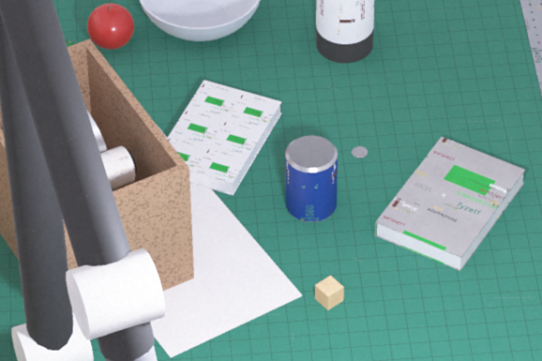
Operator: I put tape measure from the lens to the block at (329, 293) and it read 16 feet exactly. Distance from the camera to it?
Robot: 16 feet
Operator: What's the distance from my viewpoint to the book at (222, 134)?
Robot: 17 feet
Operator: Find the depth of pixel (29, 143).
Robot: 14 feet
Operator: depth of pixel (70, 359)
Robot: 15.2 feet
